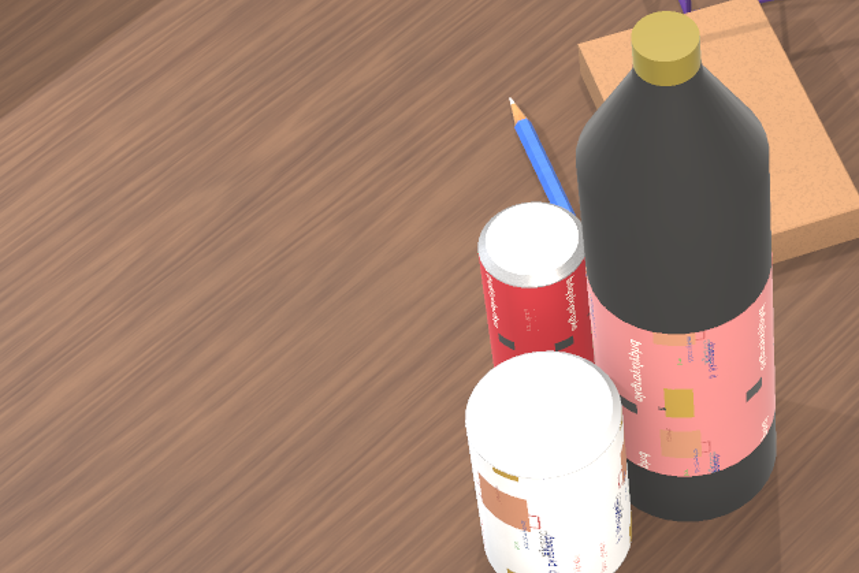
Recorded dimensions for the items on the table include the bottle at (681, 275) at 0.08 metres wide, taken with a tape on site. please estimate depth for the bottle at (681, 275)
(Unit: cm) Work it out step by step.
Real size ≈ 8.0 cm, as given
Opposite edges: (585, 269), (770, 264)
Size in the image = √((770 - 585)² + (269 - 264)²) = 185 px
Focal length ≈ 3140 px
Depth = focal length × real size / size in the image = 3140 × 8.0 / 185 = 135.8 cm
